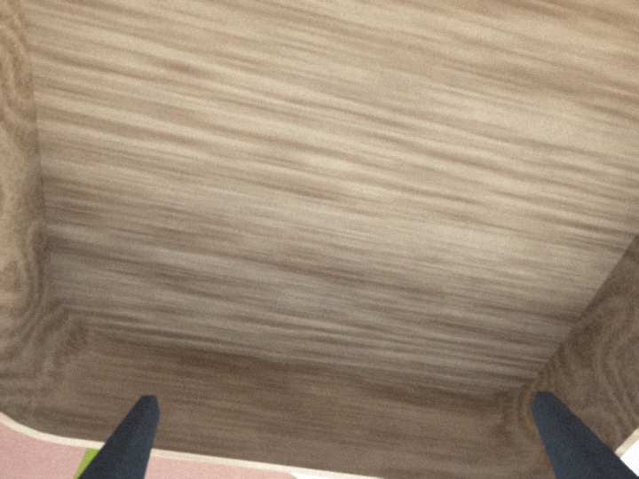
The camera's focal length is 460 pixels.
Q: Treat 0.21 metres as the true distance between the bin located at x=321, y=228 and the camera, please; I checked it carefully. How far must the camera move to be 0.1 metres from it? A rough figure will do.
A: It works out to 0.11 metres.
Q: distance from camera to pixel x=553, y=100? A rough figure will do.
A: The camera is 0.18 metres from pixel x=553, y=100.
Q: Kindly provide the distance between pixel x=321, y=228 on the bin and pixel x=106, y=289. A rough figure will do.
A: It comes to 0.11 metres.
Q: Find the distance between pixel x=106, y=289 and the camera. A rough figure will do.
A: That's 0.23 metres.
